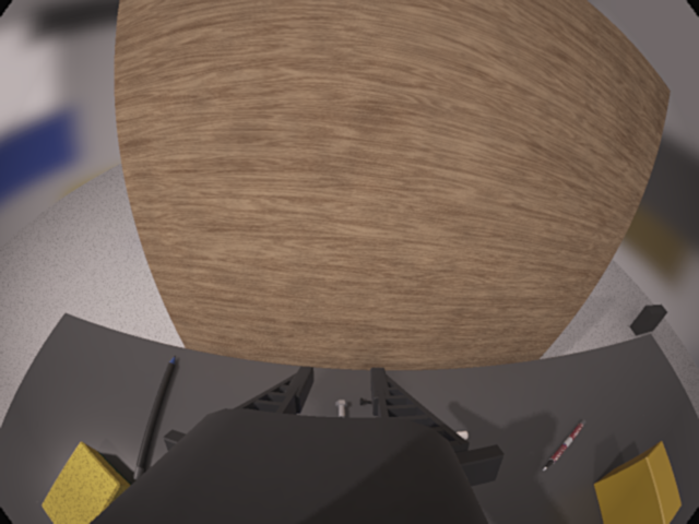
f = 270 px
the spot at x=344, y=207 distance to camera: 41.6 cm
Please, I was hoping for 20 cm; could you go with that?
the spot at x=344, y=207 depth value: 41.6 cm
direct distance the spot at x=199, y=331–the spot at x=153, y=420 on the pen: 48.6 cm
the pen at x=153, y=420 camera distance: 16.4 cm
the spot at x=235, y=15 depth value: 22.9 cm
